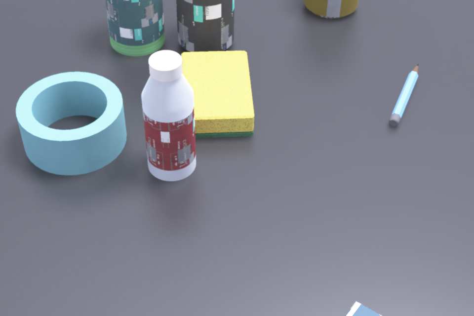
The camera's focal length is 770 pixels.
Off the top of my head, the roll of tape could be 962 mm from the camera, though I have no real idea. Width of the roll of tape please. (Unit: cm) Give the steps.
Depth: about 77.6 cm
Endpoints: (20, 130), (124, 116)
Apparent size = sqrt((124 - 20)^2 + (130 - 116)^2) = 105 px
Physical size = depth * apparent size / focal length = 77.6 * 105 / 770 = 10.6 cm
